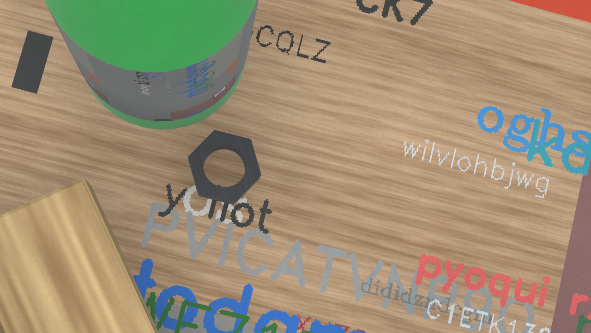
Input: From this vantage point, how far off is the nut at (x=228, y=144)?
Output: The nut at (x=228, y=144) sits about 30.7 centimetres away.
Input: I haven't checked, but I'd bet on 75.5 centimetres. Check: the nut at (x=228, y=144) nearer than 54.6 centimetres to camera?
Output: yes
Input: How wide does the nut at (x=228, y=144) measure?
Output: It measures about 2.2 centimetres.
